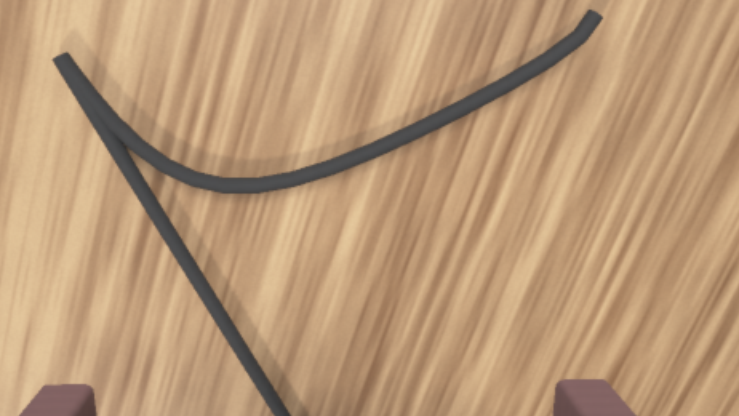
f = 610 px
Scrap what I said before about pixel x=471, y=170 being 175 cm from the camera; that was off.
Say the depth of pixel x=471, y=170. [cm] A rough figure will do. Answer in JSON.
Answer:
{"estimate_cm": 17}
